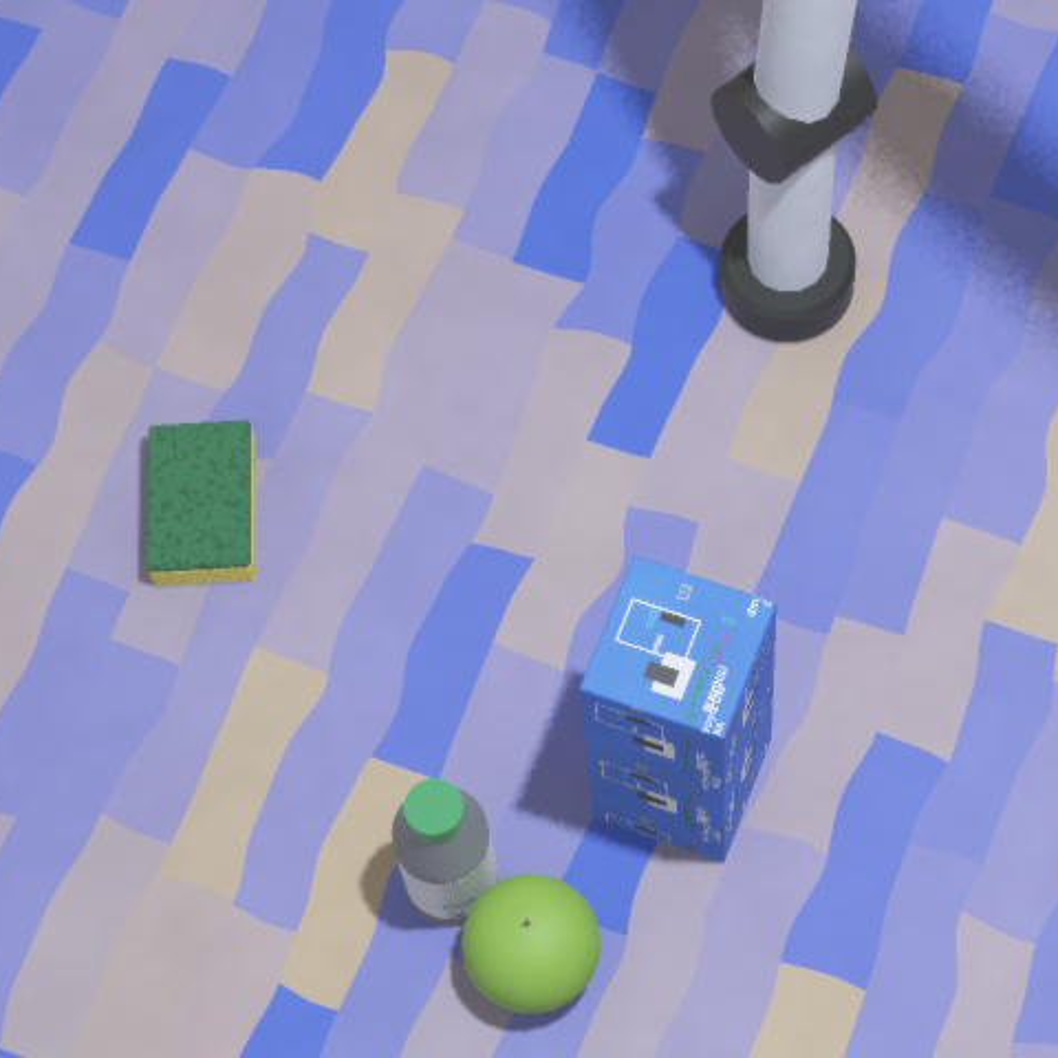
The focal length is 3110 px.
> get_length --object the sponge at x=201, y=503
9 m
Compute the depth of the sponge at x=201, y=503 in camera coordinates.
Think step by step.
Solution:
9 m can't be right, so I'll go by the picture.
Physical size ≈ 9.3 cm
Endpoints: (200, 424), (200, 583)
Size in the image = 583 - 424 = 159 px
Depth = focal length · physical size / size in the image = 3110 · 9.3 / 159 = 181.9 cm
